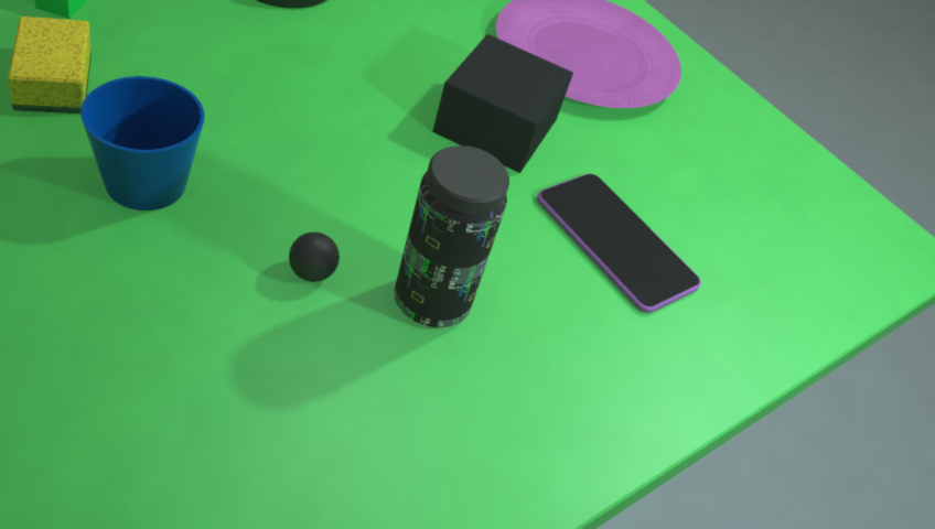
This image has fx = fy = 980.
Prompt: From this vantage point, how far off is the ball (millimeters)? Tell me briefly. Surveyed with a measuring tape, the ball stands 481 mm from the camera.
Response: According to the information above, 481 mm.

